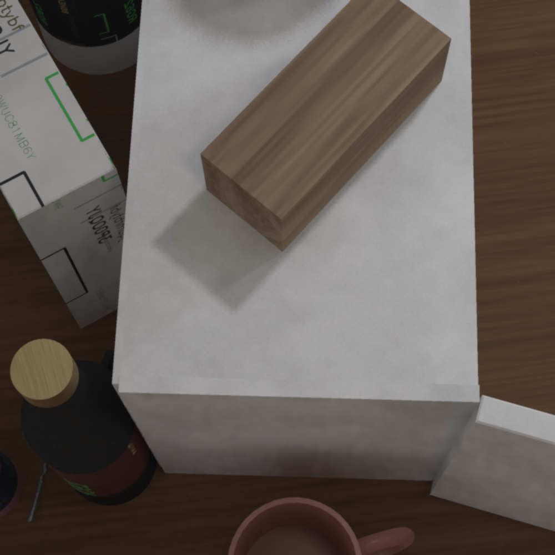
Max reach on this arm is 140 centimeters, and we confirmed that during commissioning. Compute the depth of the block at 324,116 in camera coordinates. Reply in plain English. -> 58.9 centimeters from the camera.
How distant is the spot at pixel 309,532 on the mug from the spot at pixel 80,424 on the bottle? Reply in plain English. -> ~21 centimeters
